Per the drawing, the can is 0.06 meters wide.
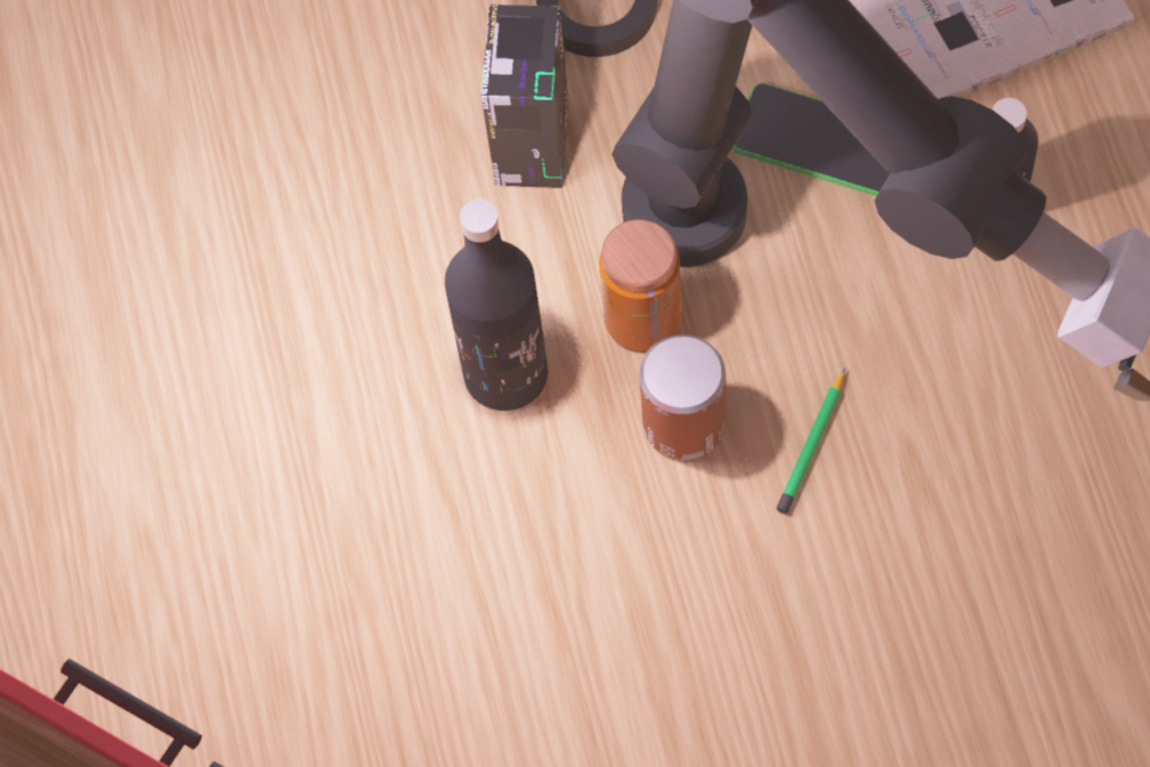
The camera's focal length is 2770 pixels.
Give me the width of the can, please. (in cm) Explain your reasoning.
Actual span = 6.0 cm (as stated)
So the width is 6.0 cm.
